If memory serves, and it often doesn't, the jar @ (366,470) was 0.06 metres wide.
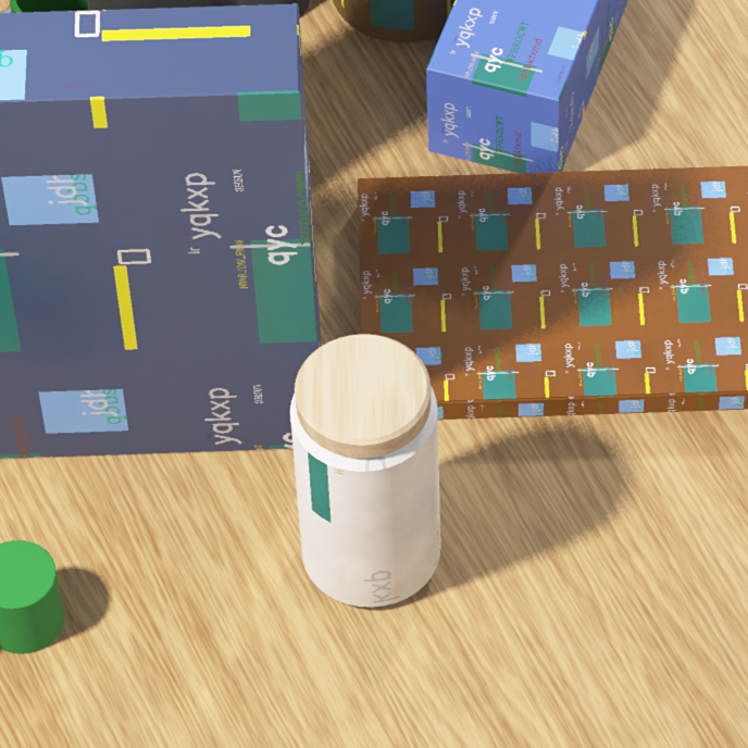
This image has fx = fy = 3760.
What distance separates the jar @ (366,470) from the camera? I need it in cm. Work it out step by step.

Real span: about 7.0 cm
Edge pixels: (296, 475), (439, 465)
Apparent span = sqrt((439 - 296)^2 + (475 - 465)^2) = 143 px
Depth = focal length * real span / apparent span = 3760 * 7.0 / 143 = 184.1 cm
